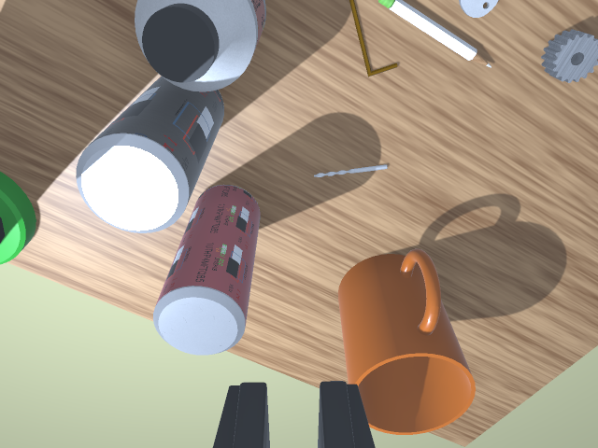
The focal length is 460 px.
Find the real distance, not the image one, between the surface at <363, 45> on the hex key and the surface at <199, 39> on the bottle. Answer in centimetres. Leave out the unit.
15.1
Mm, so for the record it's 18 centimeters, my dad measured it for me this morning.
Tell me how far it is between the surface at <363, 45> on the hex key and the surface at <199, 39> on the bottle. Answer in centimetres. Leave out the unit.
18
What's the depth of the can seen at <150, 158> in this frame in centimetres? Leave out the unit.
24.7
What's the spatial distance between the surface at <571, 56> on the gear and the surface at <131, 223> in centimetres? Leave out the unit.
34.7
